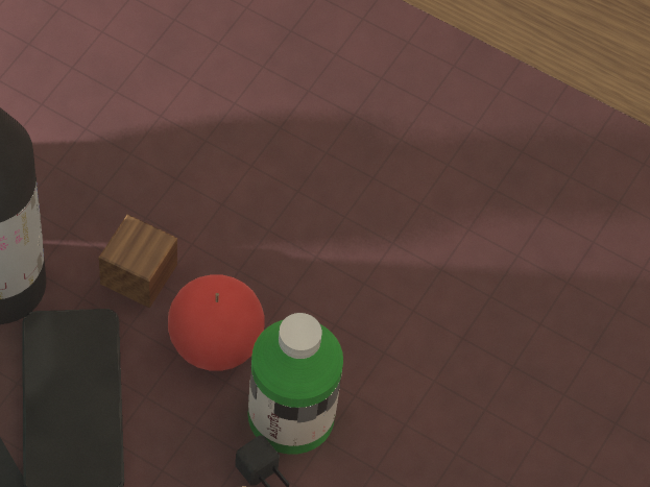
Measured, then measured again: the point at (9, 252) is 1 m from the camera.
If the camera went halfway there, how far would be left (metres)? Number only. 0.5
